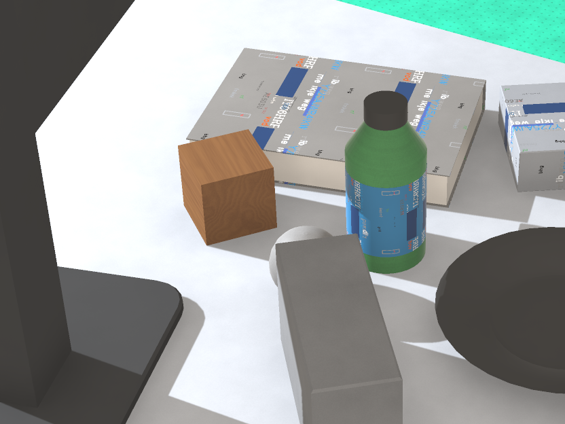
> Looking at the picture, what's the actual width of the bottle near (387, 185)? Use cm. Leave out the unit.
5.6
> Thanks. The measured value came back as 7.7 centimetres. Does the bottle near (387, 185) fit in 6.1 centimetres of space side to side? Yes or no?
No.
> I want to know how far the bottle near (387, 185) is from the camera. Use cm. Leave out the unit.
145.5
